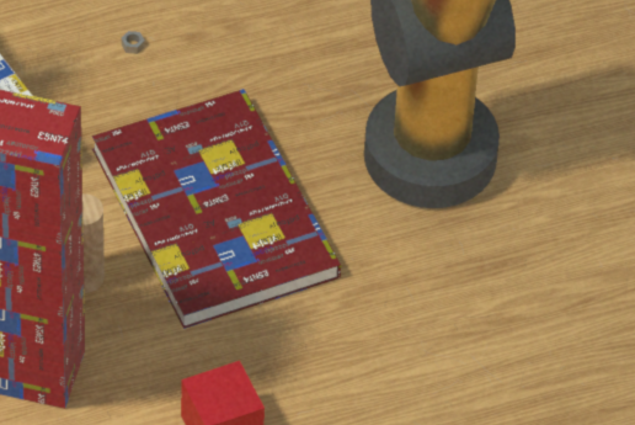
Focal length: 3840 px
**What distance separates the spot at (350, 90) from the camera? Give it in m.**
3.01

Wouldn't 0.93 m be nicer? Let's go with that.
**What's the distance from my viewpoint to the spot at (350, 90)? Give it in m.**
3.01

